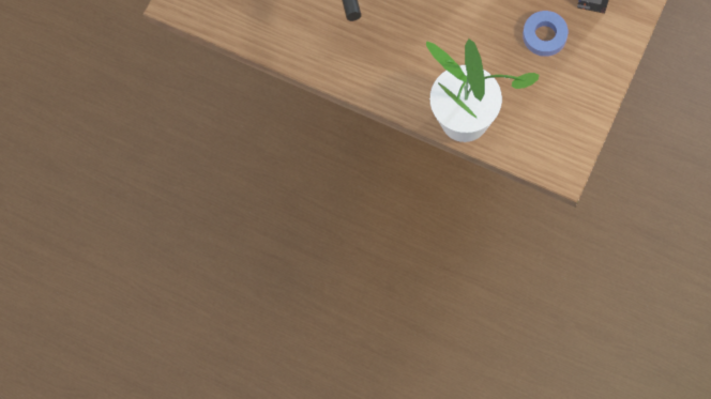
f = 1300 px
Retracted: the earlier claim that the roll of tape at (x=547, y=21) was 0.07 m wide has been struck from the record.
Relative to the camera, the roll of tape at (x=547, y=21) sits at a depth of 1.92 m.
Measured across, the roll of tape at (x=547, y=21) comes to 0.06 m.
